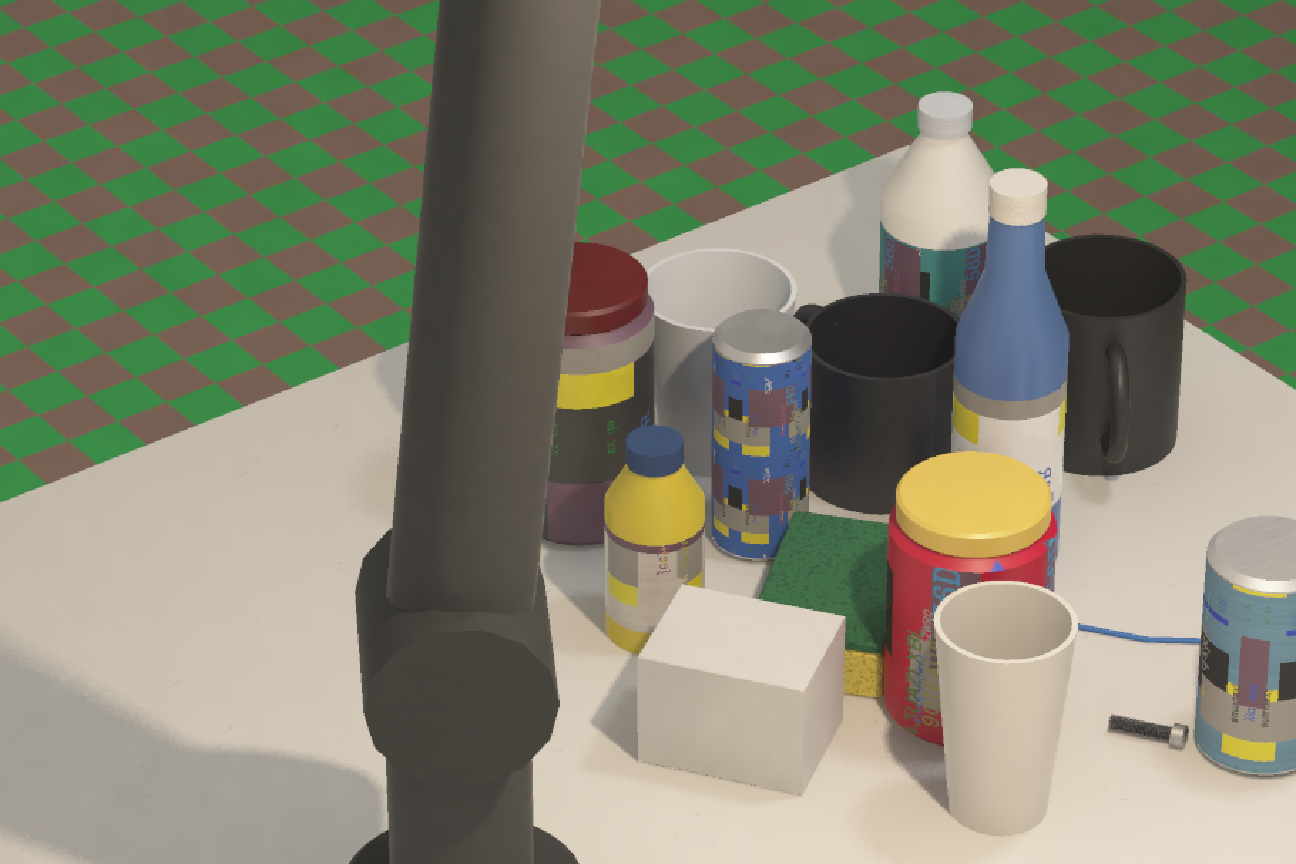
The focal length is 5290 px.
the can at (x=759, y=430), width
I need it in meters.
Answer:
0.05
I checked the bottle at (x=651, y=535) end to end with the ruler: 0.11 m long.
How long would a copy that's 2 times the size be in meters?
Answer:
0.22
